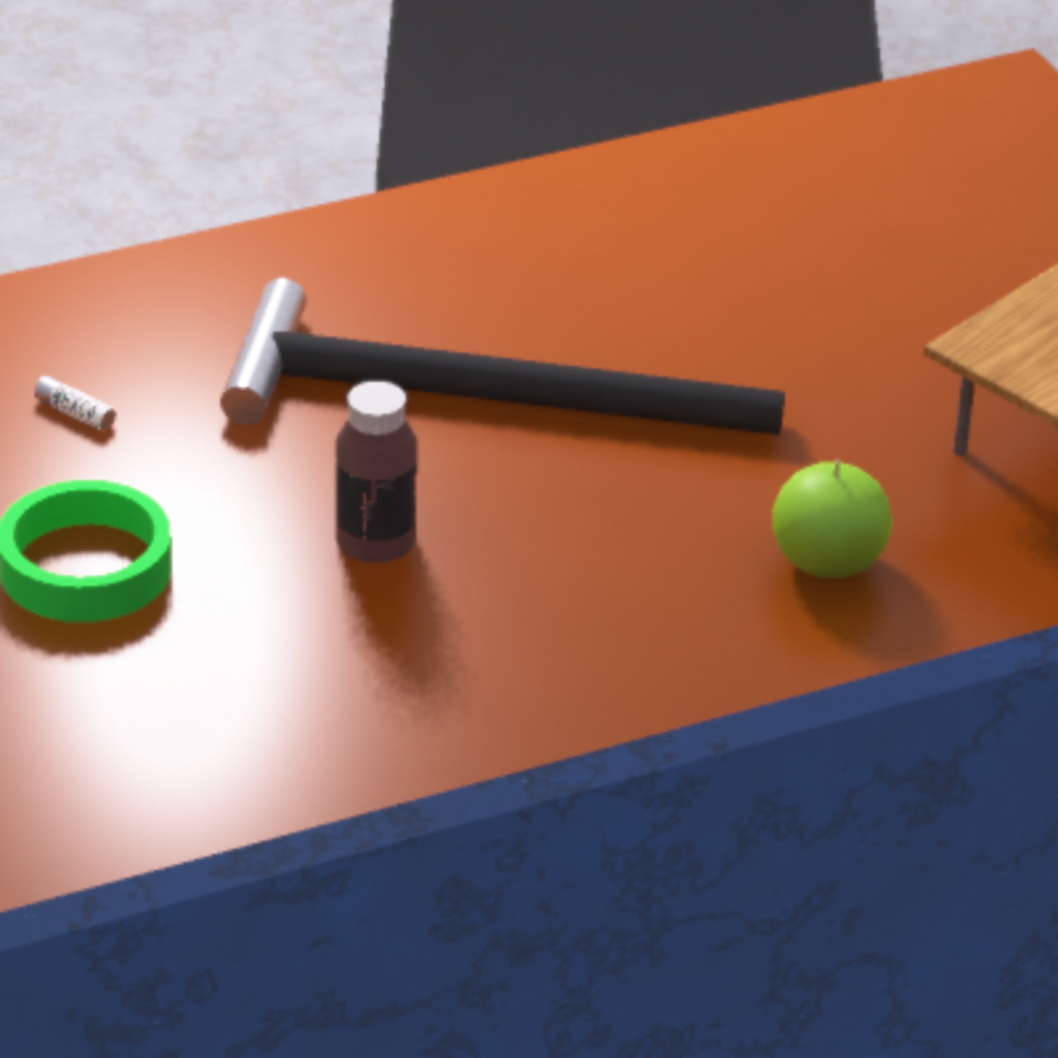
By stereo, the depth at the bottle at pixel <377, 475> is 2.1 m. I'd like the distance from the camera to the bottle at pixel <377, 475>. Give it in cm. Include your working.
Distance = 210.0 cm (as stated)
Answer: 210.0 cm
